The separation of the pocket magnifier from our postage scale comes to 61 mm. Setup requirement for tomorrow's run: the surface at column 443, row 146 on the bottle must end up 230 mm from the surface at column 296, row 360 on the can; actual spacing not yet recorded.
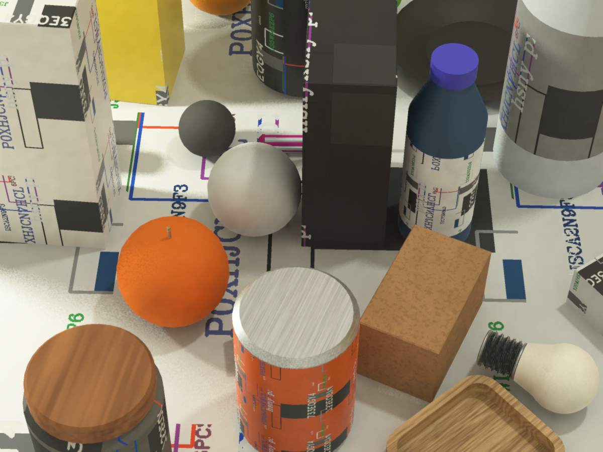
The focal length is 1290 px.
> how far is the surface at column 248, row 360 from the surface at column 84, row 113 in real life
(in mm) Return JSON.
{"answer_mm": 201}
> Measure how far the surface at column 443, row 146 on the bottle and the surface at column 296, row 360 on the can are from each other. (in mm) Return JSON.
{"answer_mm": 197}
